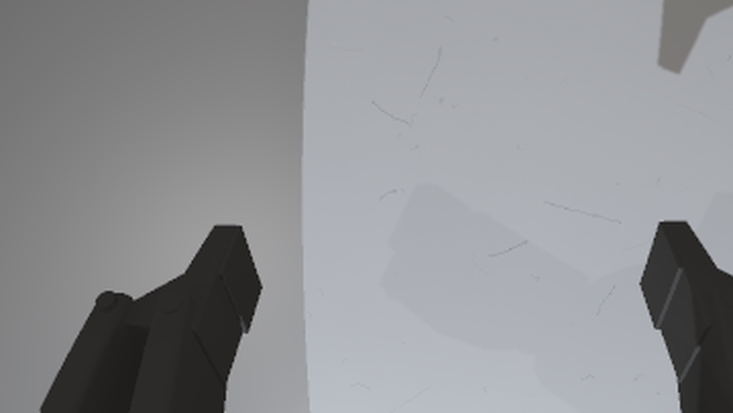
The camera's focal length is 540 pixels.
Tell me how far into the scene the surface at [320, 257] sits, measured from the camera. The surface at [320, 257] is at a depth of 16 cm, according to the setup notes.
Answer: 16 cm
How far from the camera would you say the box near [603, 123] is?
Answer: 13.4 cm
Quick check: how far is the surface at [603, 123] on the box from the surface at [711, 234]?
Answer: 4.4 cm
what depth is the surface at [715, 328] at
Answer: 7.5 cm
